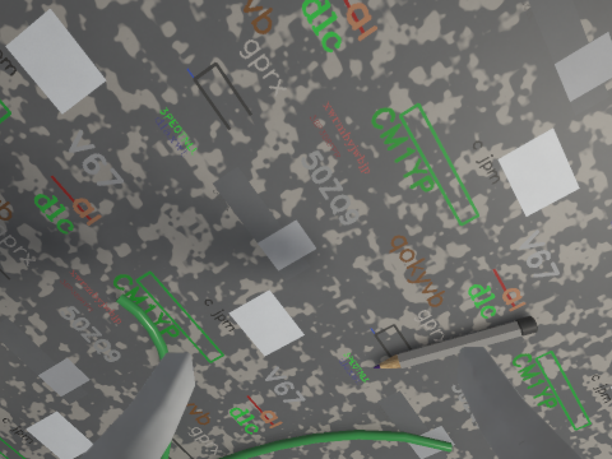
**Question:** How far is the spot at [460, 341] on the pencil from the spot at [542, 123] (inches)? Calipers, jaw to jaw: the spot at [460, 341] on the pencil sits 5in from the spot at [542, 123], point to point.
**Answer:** 5

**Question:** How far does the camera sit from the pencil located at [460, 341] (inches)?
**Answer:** 9.7

